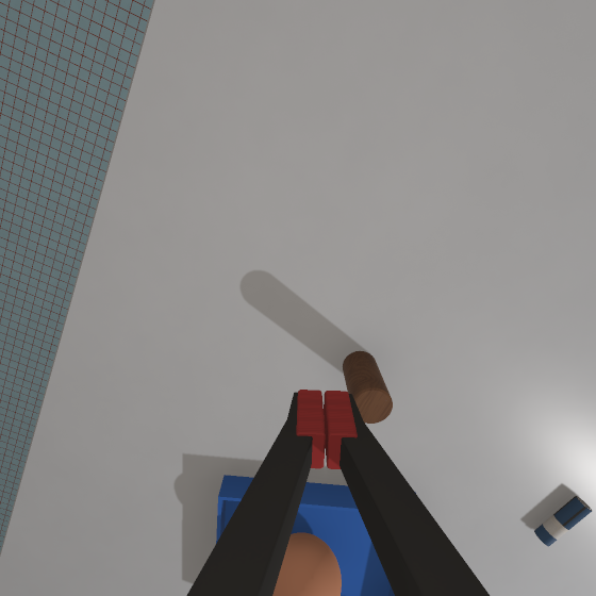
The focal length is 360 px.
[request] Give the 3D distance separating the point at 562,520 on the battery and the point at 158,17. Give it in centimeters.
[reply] approximately 49.1 centimetres
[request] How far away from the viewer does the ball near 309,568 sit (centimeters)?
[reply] approximately 28.4 centimetres
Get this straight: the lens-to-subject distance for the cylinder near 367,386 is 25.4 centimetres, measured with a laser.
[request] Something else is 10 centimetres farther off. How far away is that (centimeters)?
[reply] 35.4 centimetres
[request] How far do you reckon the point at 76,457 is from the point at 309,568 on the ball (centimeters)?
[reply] approximately 23.9 centimetres
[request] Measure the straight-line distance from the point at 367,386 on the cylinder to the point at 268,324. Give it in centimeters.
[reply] approximately 9.8 centimetres
